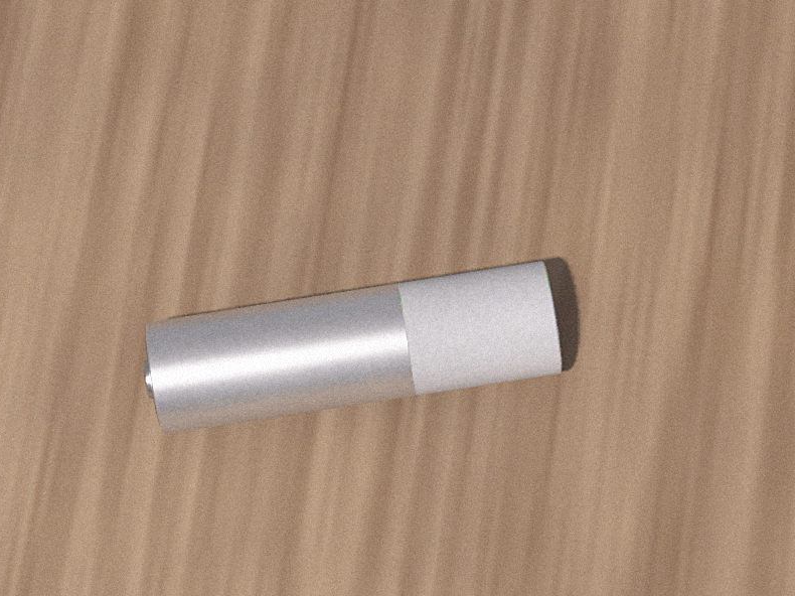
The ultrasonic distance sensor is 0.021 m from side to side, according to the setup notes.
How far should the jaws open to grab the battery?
0.018 m, roughly.

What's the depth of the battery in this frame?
Looks like 0.472 m.

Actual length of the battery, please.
Estimated 0.066 m.

